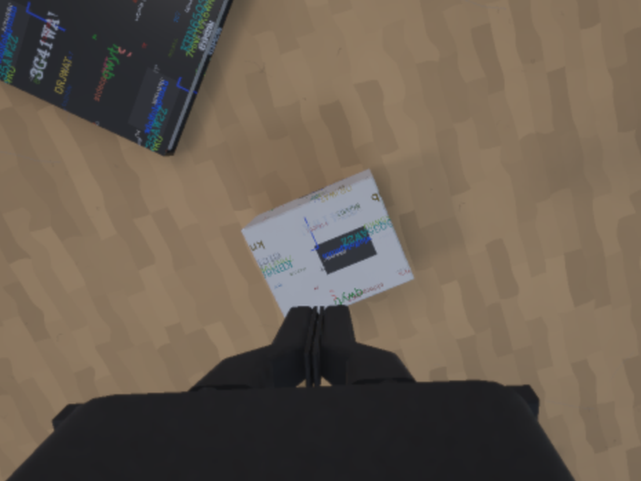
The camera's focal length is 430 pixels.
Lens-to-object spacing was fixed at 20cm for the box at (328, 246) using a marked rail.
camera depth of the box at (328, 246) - 20cm
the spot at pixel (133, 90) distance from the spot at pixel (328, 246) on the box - 12cm
